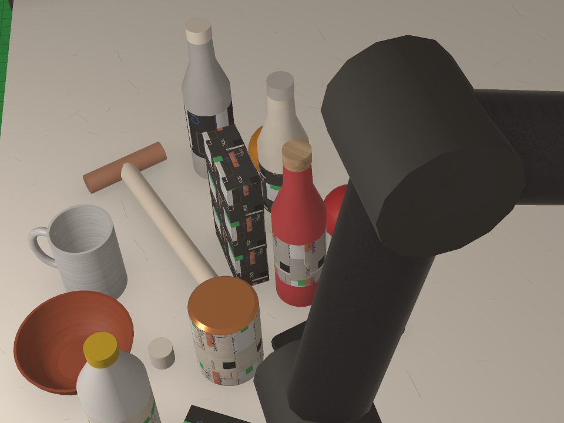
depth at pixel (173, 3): 1.46m
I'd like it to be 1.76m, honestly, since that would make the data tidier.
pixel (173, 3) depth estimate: 1.46m
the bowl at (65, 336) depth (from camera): 1.04m
